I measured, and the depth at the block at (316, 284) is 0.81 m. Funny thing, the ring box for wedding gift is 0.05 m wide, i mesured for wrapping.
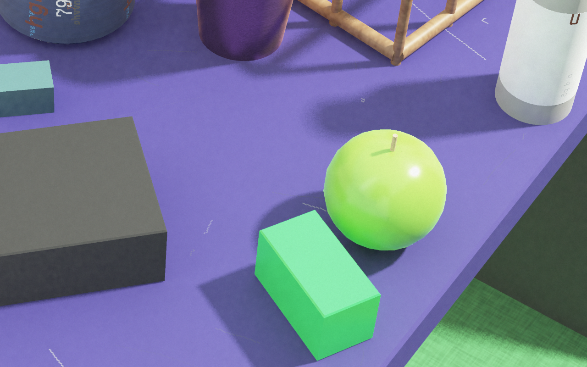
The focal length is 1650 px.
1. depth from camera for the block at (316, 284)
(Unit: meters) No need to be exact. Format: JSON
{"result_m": 0.81}
